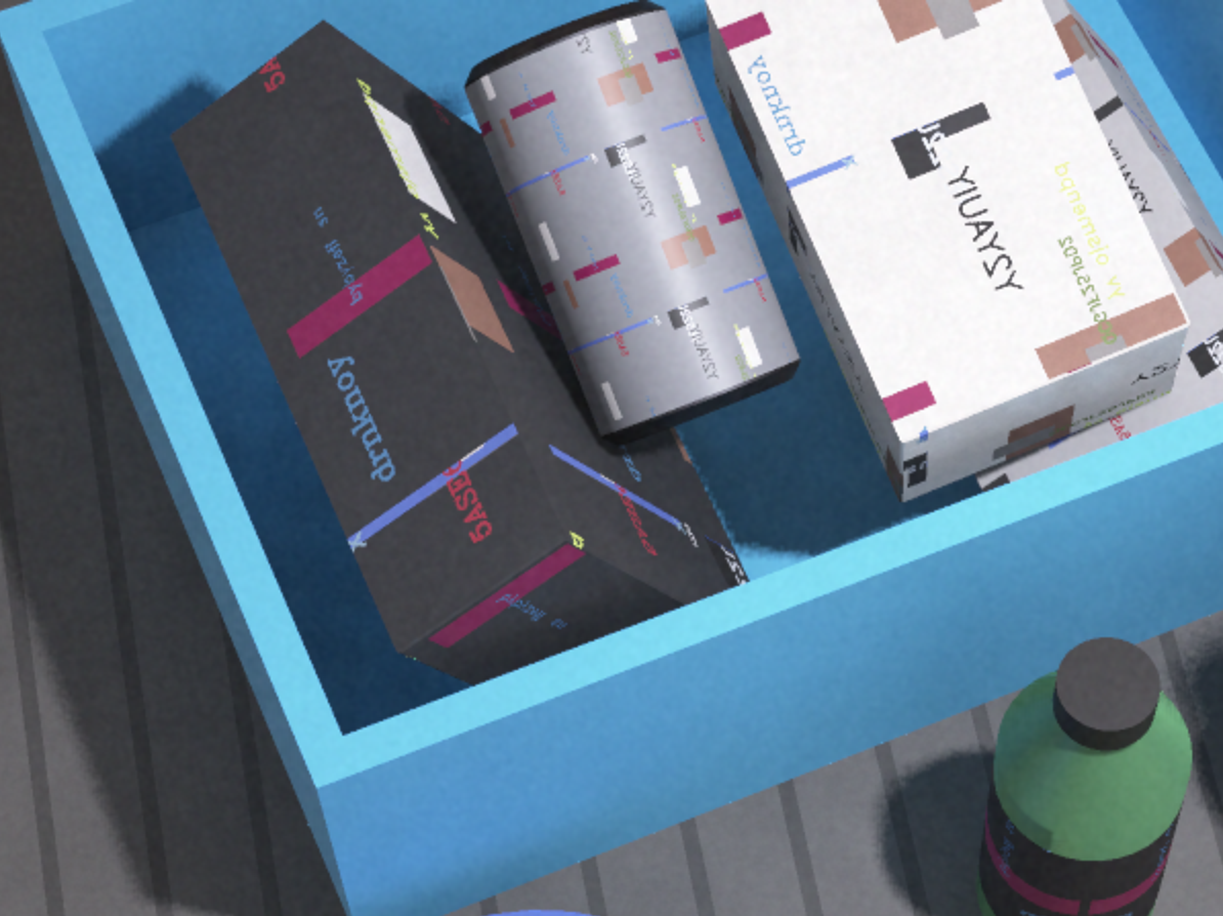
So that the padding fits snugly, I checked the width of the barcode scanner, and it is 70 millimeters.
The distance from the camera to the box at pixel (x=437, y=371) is 1003 millimeters.
